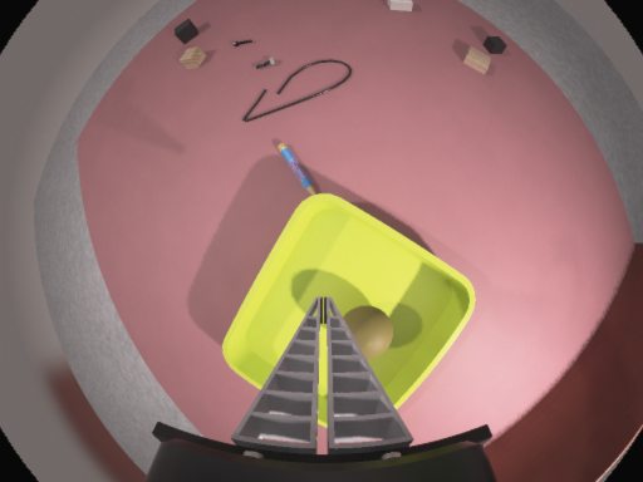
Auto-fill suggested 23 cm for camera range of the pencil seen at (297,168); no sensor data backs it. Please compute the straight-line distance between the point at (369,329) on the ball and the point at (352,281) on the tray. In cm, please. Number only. 6.7
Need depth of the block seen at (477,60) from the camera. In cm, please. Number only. 20.9
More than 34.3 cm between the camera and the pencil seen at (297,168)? No.
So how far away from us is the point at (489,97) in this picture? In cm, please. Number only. 22.5
